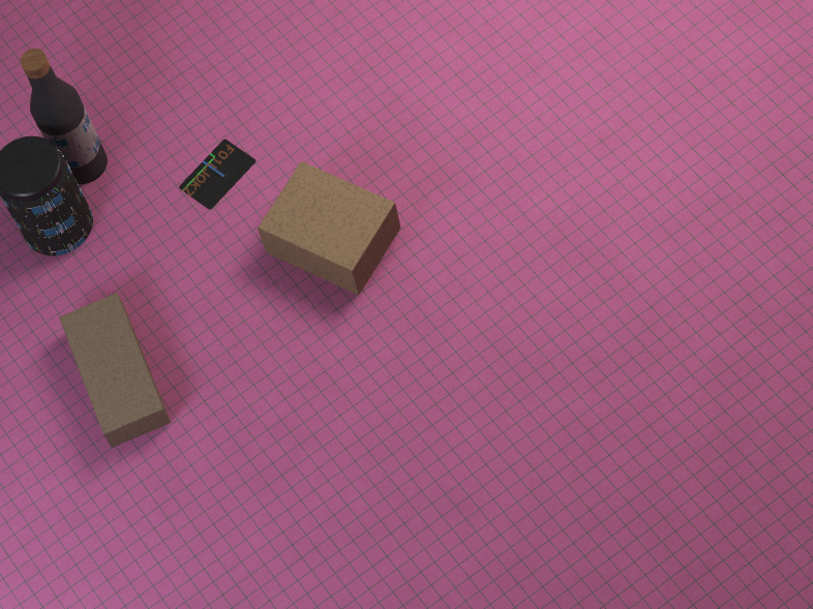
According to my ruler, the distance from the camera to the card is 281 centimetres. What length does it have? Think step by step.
Distance ≈ 281.0 cm (from the question)
Endpoints: (194, 198), (240, 150)
Apparent size = √((240 − 194)² + (198 − 150)²) = 66 px
Focal length ≈ 1980 px
Real size = distance × apparent size / focal length = 281.0 × 66 / 1980 = 9.4 cm
